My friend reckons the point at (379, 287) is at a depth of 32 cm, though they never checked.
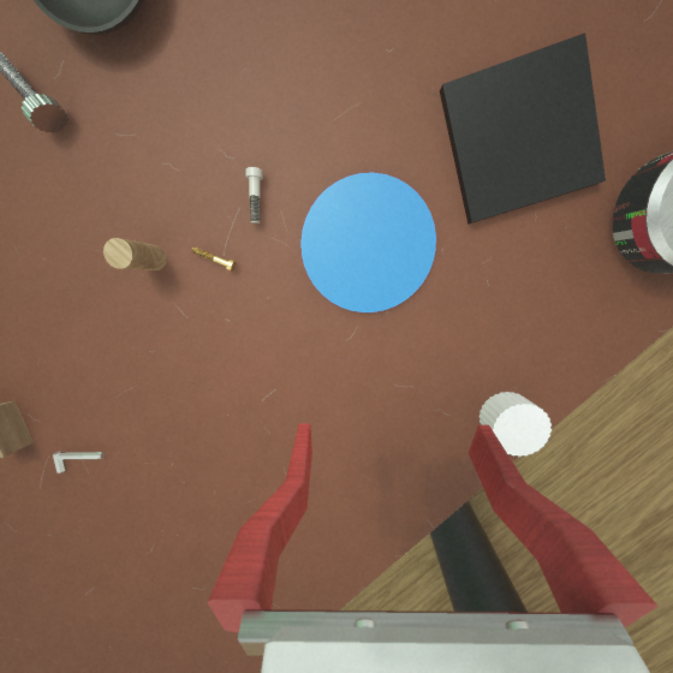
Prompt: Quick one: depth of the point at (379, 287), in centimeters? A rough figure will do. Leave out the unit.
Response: 24

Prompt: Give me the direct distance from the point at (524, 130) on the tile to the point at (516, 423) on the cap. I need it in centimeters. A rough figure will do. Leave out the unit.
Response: 21

